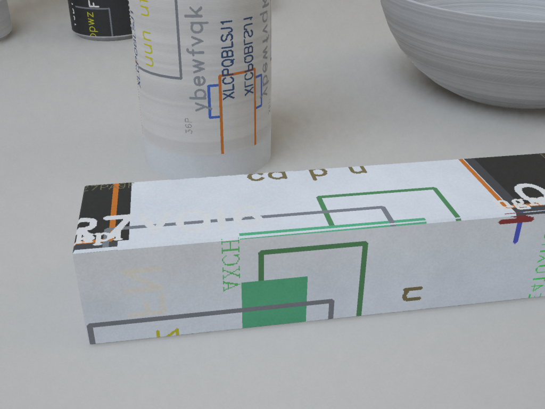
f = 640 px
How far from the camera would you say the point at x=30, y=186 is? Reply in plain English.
Somewhere near 0.31 m.

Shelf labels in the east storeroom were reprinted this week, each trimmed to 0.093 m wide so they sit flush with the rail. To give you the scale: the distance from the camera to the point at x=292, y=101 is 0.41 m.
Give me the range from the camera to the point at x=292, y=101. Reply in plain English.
That's 0.41 m.

